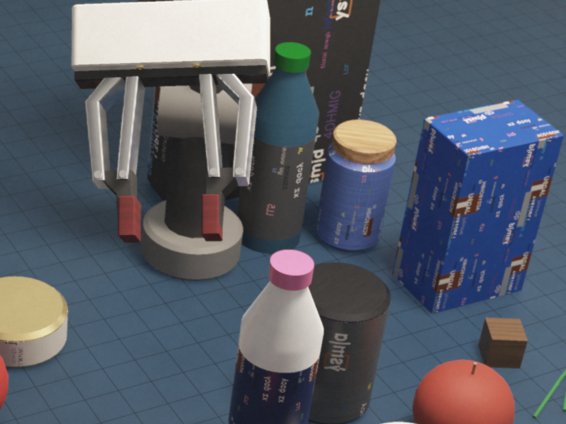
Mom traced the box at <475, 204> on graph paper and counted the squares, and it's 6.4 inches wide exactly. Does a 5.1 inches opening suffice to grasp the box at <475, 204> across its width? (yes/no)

no

